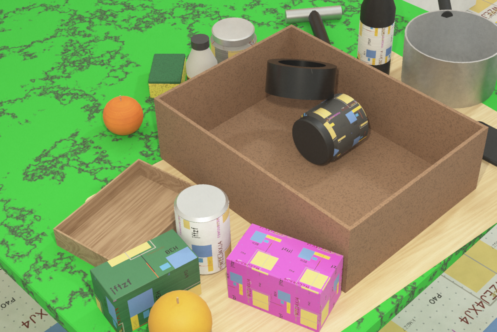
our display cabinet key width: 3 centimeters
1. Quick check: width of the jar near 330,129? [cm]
8.4 centimeters
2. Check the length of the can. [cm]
12.6 centimeters
